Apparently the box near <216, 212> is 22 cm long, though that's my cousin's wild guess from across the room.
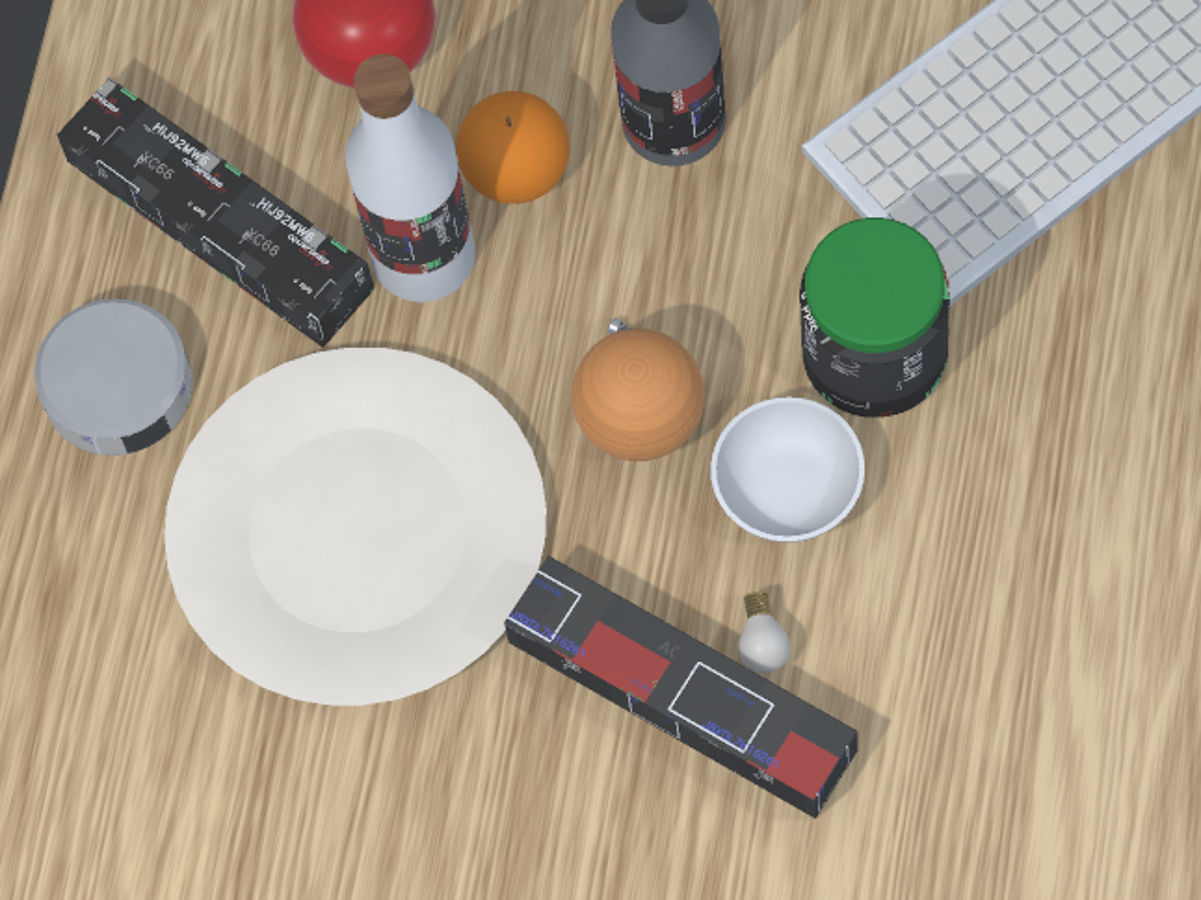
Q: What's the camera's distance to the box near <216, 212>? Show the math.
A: Physical size: about 20.1 cm
Endpoints: (78, 111), (353, 311)
Size in the image = sqrt((353 - 78)^2 + (311 - 111)^2) = 340 px
Focal length: about 4420 px
Depth = focal length * physical size / size in the image = 4420 * 20.1 / 340 = 261.3 cm
